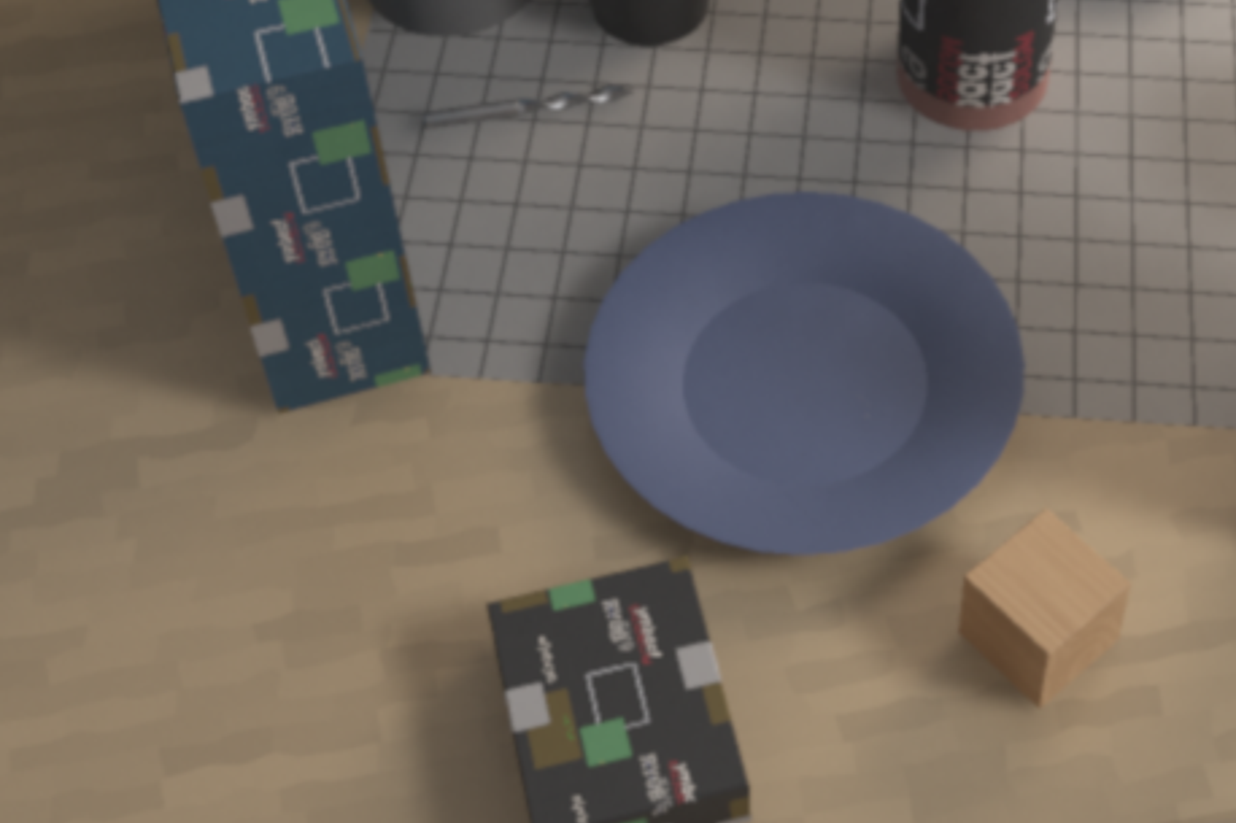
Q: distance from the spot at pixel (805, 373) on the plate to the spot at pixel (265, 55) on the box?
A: That's roughly 23.9 cm.
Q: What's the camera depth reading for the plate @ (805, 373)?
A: It's about 84.8 cm away.
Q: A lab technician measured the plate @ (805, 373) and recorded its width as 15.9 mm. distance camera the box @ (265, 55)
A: 71.8 cm or so.
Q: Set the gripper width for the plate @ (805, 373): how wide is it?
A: About 15.9 cm, going by the photo. Is 15.9 mm a typo?
